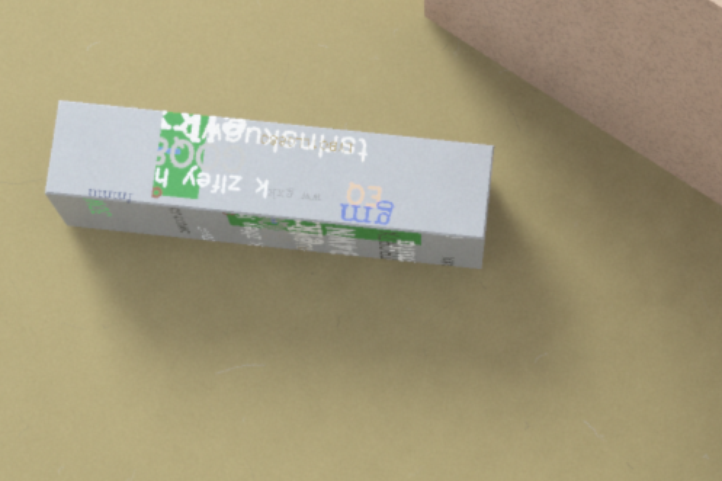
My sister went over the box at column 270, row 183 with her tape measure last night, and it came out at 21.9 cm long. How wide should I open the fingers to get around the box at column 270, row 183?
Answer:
6.4 cm
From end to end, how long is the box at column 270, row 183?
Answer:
21.9 cm
